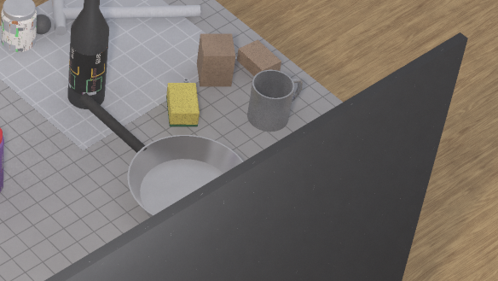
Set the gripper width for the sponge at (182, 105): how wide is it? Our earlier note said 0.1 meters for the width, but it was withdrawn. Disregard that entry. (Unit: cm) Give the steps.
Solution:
Distance from the camera ≈ 333.2 cm
Opposite edges: (167, 105), (198, 105)
Size in pixels = 198 − 167 = 31 px
Focal length ≈ 1650 px
Actual size = distance from the camera × size in pixels ÷ focal length = 333.2 × 31 ÷ 1650 = 6.3 cm
